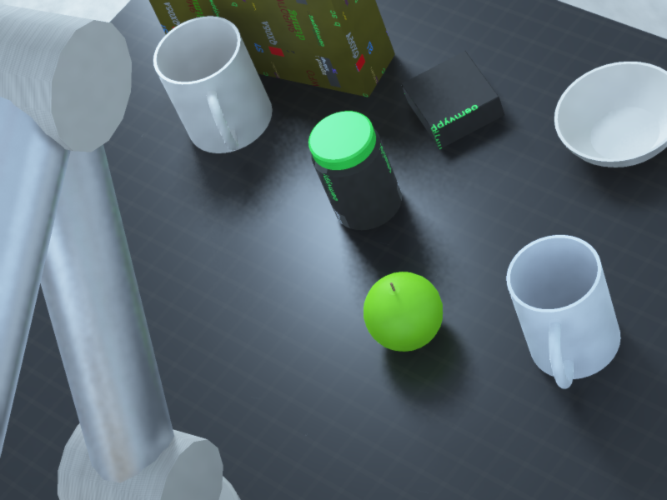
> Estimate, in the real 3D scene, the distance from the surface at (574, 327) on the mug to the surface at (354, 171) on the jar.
0.28 meters
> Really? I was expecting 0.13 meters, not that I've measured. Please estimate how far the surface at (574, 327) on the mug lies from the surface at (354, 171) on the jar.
0.28 meters
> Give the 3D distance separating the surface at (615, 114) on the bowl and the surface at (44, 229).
0.7 meters
